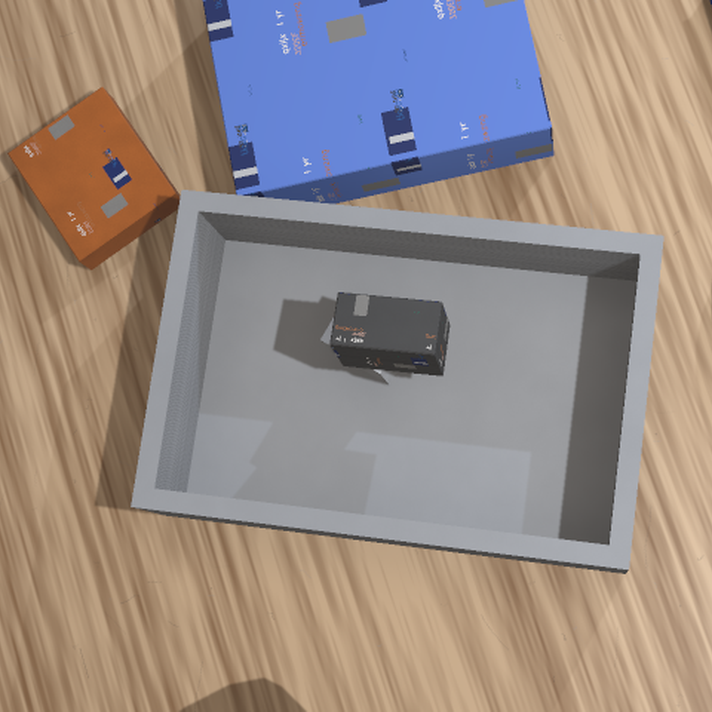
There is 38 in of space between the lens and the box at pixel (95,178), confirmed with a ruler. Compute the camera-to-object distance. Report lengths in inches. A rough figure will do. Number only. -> 38
